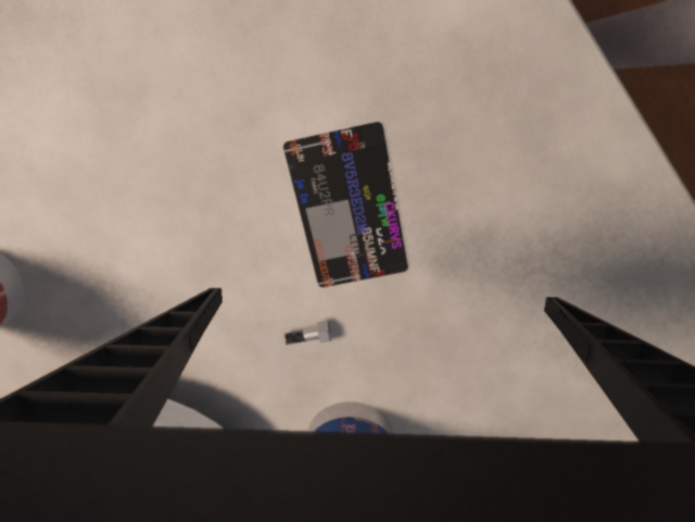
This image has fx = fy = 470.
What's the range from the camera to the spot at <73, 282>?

0.276 m

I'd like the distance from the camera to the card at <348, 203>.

0.257 m

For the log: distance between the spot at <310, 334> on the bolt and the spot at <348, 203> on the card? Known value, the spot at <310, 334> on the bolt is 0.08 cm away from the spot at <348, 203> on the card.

About 0.08 m, going by the photo. Is 0.08 cm a typo?

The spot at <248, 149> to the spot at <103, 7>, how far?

0.094 m

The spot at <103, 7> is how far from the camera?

0.225 m

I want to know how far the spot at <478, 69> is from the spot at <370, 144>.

0.065 m

